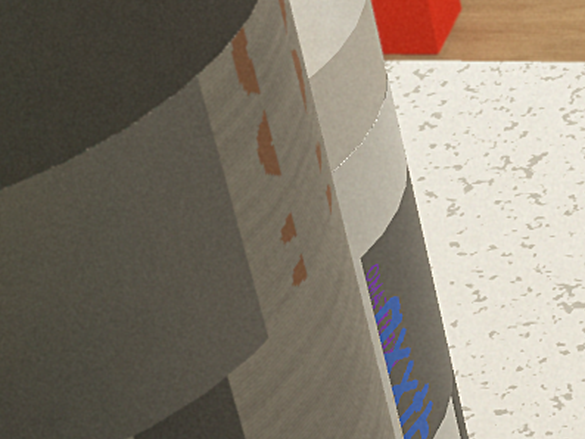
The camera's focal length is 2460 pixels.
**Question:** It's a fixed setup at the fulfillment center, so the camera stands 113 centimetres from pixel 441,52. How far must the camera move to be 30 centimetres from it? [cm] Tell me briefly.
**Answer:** Going by the figure you gave, it's 83 centimetres.

